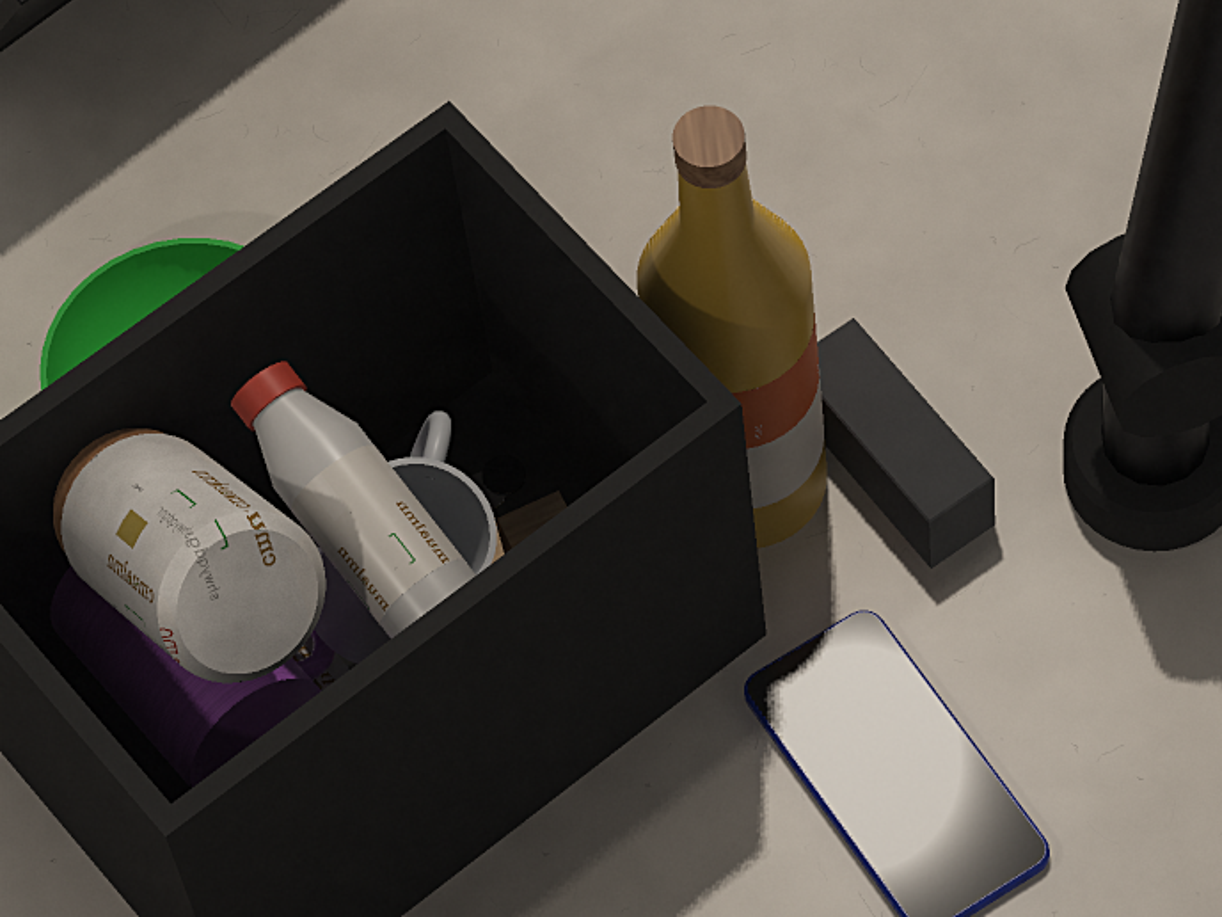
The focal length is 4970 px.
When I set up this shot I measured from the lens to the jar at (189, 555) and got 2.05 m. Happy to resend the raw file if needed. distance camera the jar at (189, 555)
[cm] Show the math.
Distance from the camera ~ 205.0 cm (given)
So the depth is 205.0 cm.
